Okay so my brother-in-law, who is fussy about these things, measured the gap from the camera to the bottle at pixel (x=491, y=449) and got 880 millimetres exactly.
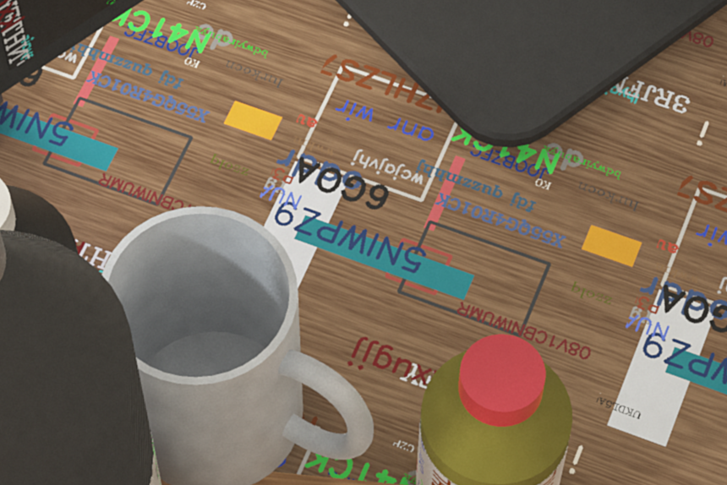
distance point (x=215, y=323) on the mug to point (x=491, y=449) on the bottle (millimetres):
179
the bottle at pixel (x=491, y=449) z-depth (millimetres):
880
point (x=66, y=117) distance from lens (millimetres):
1074
